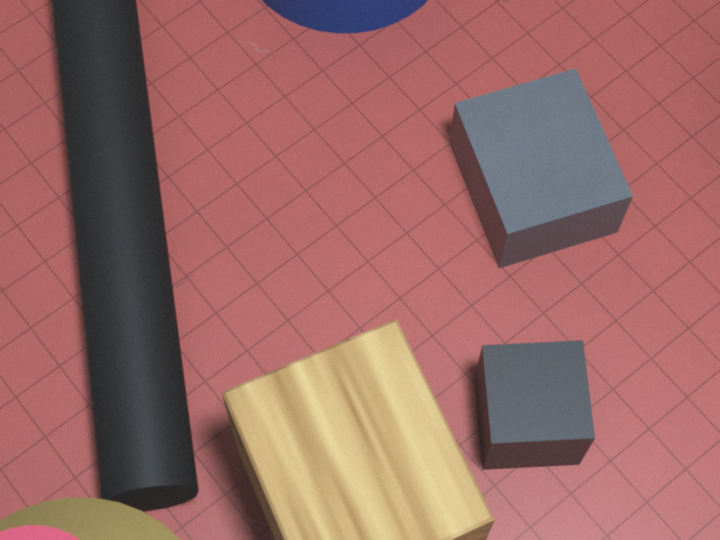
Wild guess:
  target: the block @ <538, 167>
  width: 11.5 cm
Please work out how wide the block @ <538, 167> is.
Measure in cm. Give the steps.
Distance from the camera ≈ 39.4 cm
Opposite edges: (470, 193), (607, 139)
Apparent size = √((607 - 470)² + (193 - 139)²) = 147 px
Focal length ≈ 1390 px
Physical size = distance from the camera · apparent size / focal length = 39.4 · 147 / 1390 = 4.2 cm
